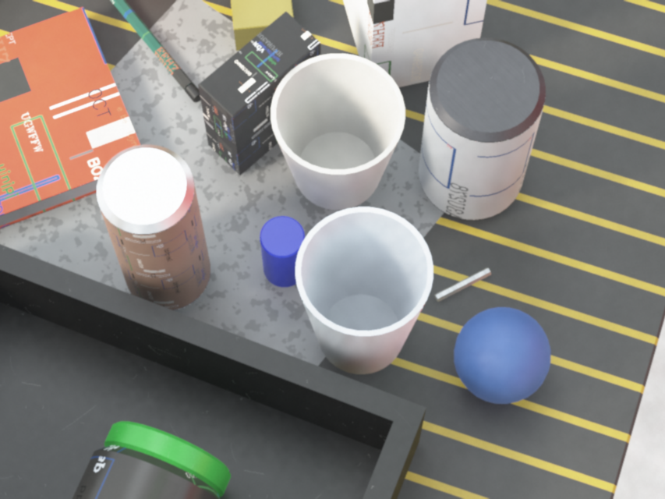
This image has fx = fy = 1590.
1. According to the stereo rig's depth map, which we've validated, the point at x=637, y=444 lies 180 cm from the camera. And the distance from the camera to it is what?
180 cm.
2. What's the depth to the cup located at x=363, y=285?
96.3 cm.
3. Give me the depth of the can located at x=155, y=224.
85.1 cm.
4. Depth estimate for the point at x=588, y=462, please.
94 cm.
